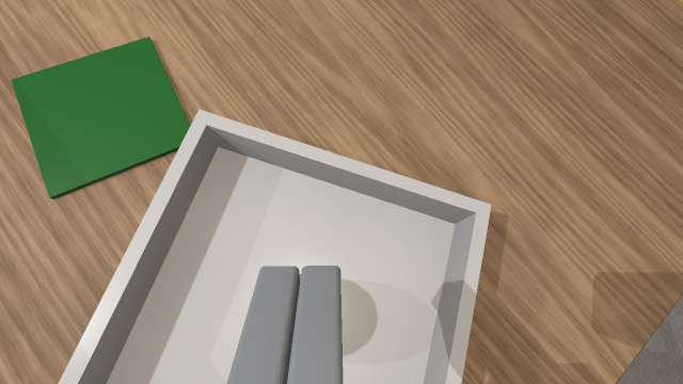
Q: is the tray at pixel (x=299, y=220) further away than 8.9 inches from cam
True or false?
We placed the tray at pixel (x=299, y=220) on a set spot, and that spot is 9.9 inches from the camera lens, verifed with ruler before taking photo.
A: True
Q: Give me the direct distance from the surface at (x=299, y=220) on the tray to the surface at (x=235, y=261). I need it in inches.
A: I get 2 inches.
